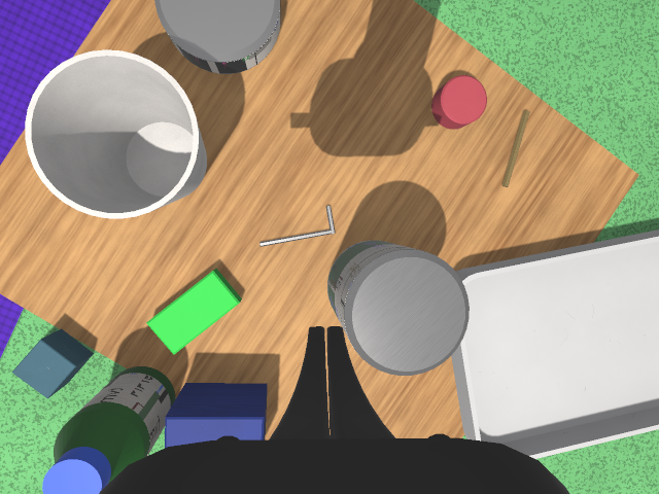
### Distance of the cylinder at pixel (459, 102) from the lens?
Estimated at 33.6 centimeters.

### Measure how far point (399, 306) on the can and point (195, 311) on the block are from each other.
About 16.1 centimeters apart.

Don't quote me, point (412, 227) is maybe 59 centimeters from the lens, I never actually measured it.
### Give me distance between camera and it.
It's roughly 36.3 centimeters from the lens.

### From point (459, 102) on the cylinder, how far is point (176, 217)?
approx 23.2 centimeters

